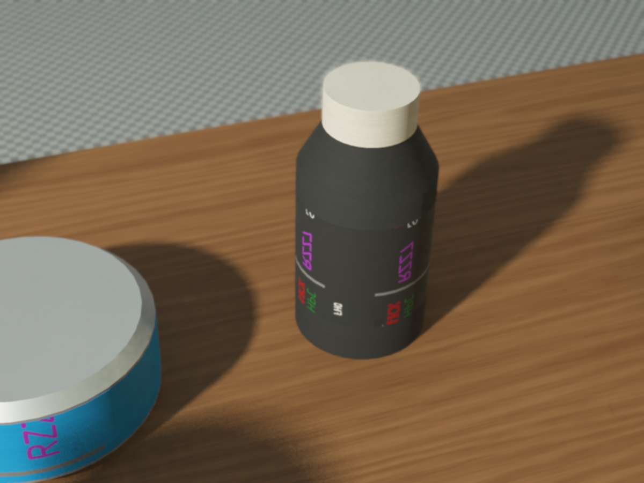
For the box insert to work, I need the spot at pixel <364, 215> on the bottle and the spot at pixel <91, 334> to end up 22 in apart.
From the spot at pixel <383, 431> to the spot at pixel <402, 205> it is 3 in.
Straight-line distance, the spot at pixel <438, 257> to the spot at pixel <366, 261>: 3 in.
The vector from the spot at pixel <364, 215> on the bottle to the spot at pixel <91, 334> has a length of 4 in.
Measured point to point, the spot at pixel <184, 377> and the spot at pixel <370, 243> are 3 in apart.
